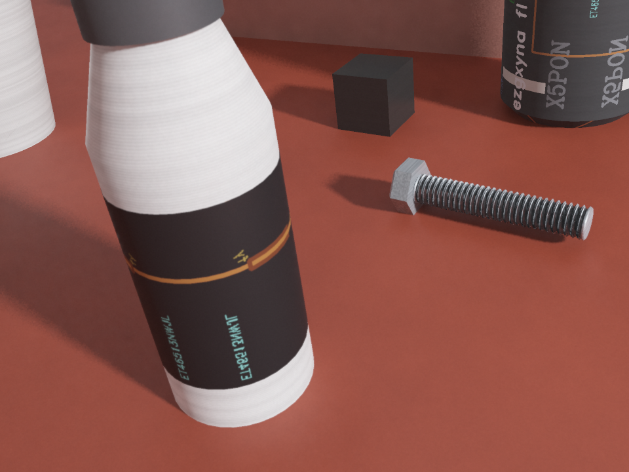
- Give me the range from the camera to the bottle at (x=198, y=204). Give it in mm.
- 137 mm
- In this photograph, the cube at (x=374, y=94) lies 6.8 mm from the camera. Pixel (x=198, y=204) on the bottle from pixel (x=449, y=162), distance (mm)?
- 170 mm
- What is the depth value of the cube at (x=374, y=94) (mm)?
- I think there's been a mix-up: it looks like 302 mm, not 6.8 mm.
